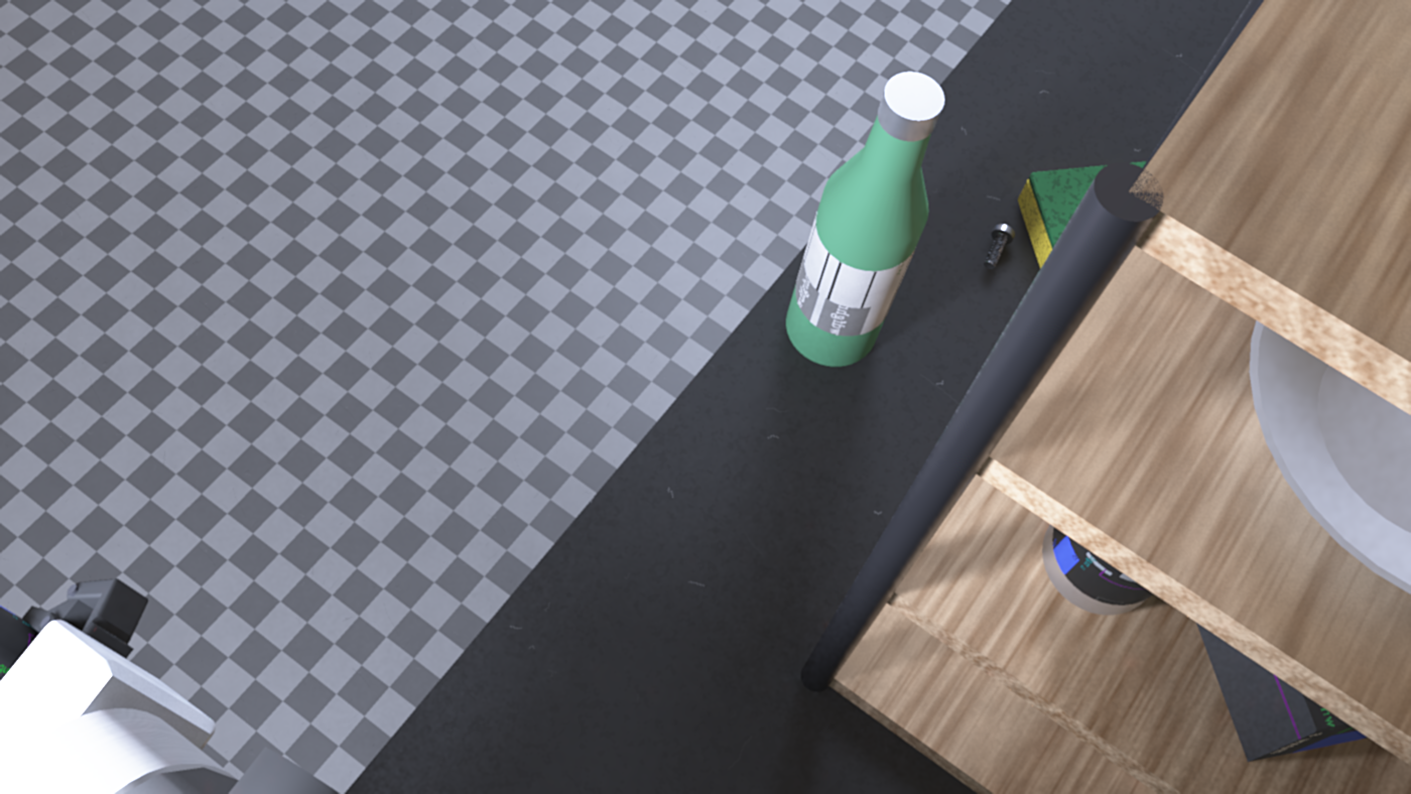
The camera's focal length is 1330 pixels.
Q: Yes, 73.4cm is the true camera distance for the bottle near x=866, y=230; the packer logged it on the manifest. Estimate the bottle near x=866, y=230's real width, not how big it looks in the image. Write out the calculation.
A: Distance from the camera: about 73.4 cm, as given
Edges: (822, 198), (918, 239)
Size in the image = sqrt((918 - 822)^2 + (239 - 198)^2) = 104 px
Physical size = distance from the camera * size in the image / focal length = 73.4 * 104 / 1330 = 5.7 cm
